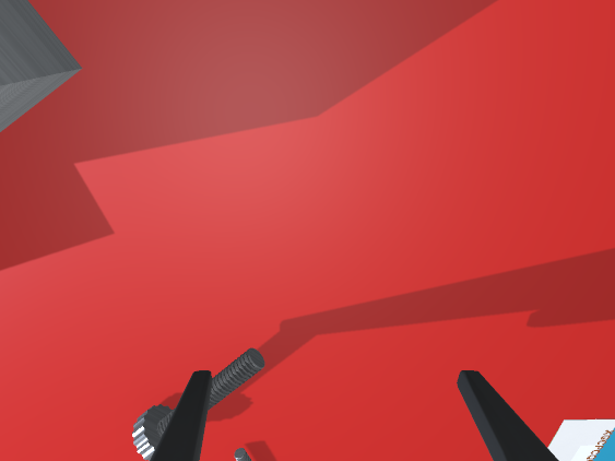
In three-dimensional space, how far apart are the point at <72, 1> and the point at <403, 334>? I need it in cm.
13.6 cm
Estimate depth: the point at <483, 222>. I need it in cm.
12.6 cm
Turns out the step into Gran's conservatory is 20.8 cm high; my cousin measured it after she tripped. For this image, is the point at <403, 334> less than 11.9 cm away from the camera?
no
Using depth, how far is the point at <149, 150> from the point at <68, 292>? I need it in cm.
5.4 cm
